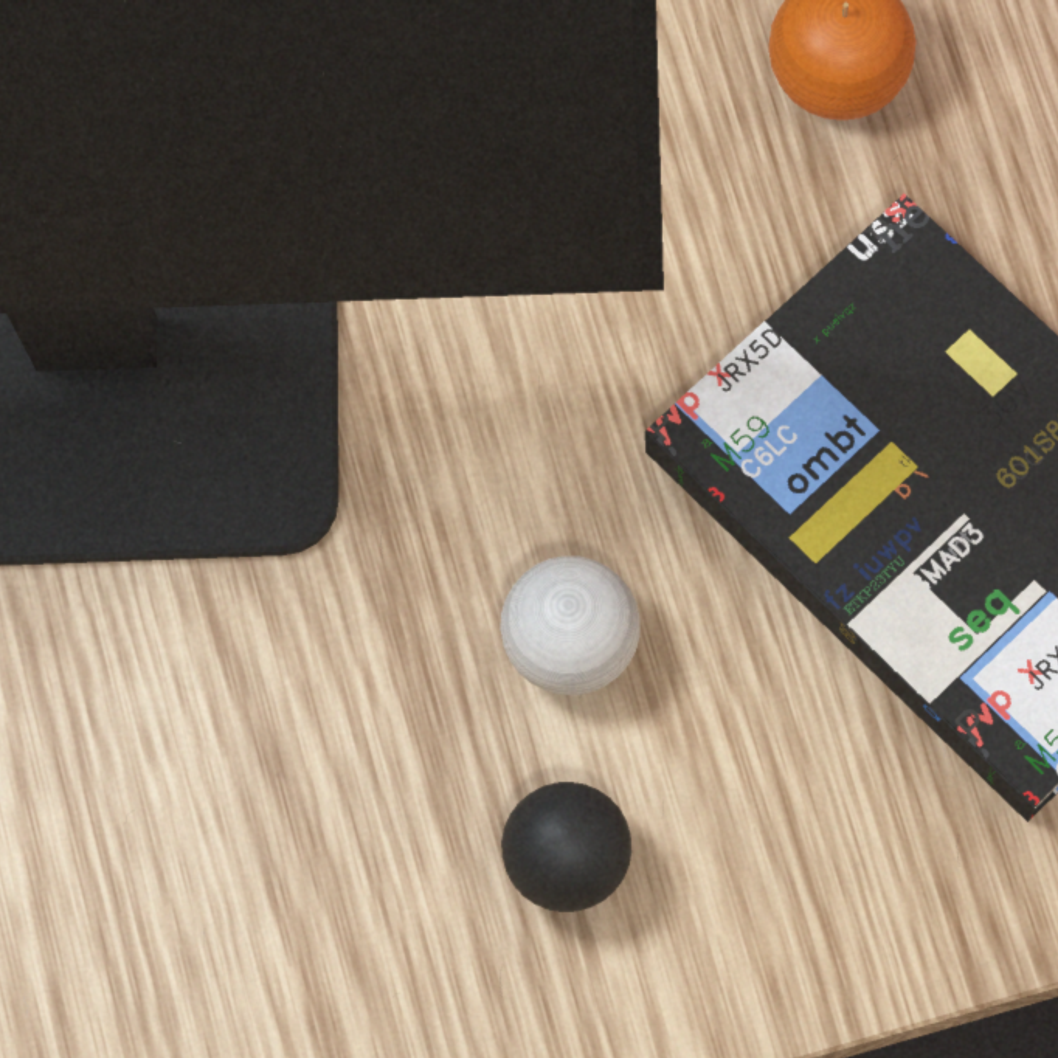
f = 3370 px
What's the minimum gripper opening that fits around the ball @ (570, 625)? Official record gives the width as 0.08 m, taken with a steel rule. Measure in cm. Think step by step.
Physical span = 8.0 cm (your figure)
Answer: 8.0 cm
